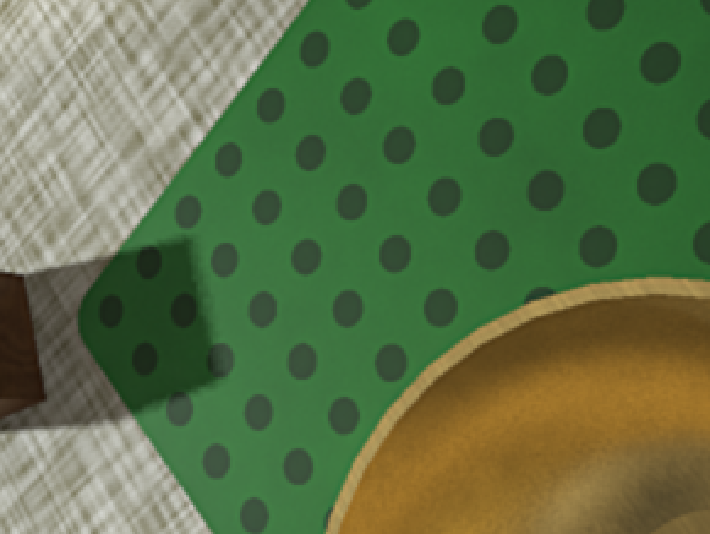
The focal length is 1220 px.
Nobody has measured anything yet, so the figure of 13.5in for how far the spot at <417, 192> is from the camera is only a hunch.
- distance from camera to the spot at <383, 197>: 13in.
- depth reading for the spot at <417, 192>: 12.8in.
